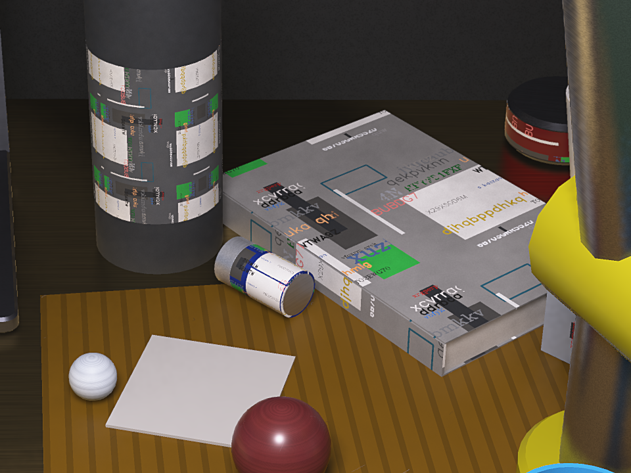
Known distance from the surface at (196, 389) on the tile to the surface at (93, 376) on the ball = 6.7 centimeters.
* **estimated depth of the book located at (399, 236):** 121.2 centimeters
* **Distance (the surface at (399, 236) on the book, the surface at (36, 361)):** 25.9 centimeters
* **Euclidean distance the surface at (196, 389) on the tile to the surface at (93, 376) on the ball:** 6.7 centimeters
